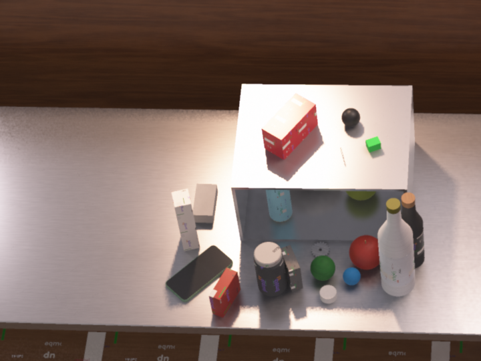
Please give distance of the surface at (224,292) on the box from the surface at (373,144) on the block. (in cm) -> 46
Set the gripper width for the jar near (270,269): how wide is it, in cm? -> 6
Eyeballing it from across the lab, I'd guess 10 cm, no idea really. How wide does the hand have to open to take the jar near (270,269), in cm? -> 6
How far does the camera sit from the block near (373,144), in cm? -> 442
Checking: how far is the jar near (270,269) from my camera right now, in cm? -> 438
